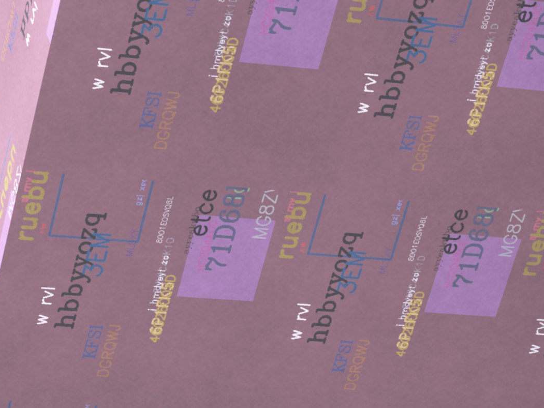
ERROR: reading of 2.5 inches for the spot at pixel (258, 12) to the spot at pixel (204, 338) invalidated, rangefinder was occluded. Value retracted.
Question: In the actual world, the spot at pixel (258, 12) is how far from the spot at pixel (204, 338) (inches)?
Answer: About 3.4 inches.

